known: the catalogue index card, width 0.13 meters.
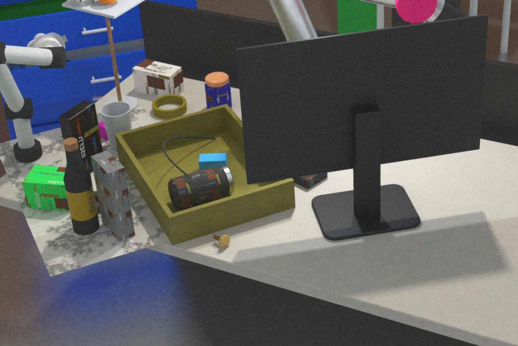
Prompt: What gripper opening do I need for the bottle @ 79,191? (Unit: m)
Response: 0.06 meters.

